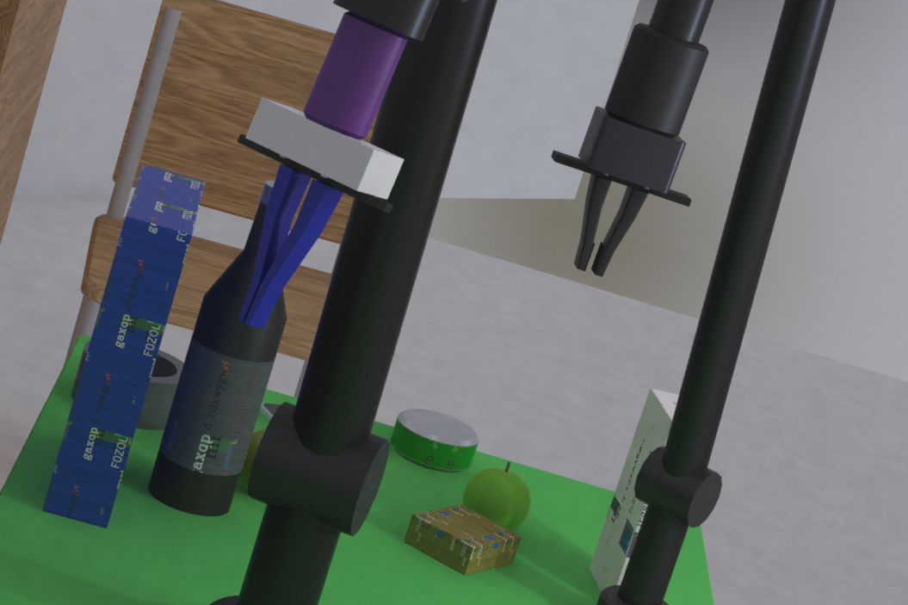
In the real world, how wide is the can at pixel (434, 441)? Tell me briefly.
roughly 0.3 ft

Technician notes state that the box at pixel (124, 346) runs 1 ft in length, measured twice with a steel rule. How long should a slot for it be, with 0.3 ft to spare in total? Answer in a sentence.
It works out to 1.3 ft.

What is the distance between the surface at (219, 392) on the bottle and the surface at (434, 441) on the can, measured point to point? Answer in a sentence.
It comes to 1.2 ft.

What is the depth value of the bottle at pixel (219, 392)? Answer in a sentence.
That's 8.3 ft.

